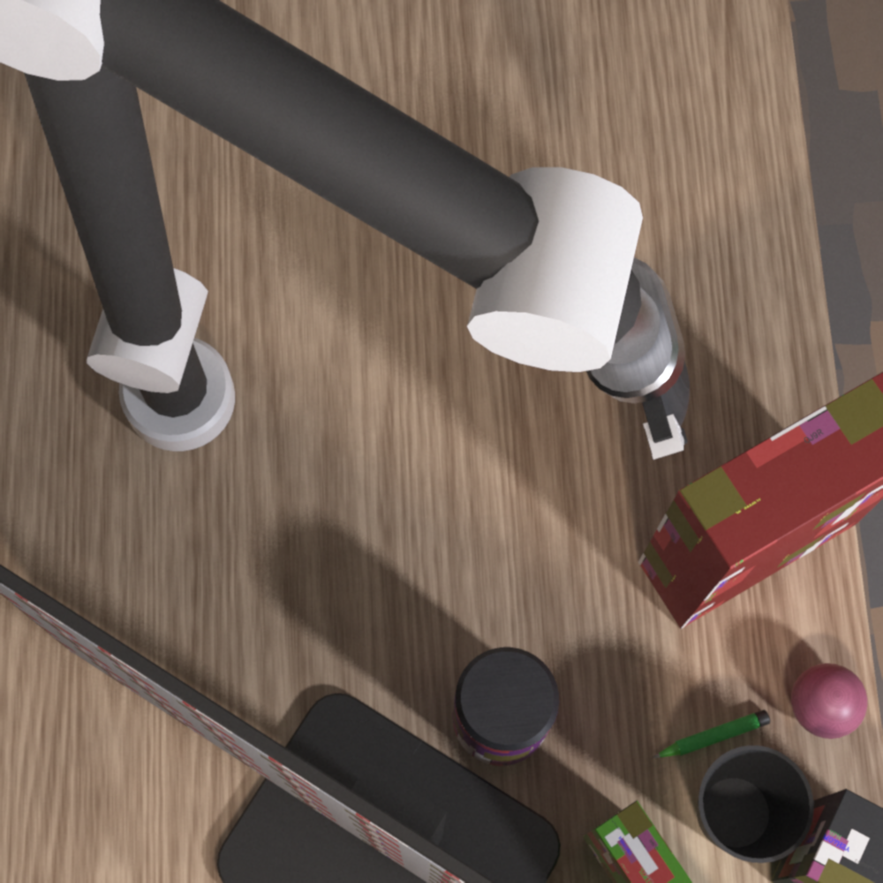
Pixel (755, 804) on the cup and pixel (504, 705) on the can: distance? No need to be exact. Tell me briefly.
~23 cm
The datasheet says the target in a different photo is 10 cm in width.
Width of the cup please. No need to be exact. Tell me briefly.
roughly 8 cm
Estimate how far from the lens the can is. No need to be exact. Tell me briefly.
Approximately 117 cm.
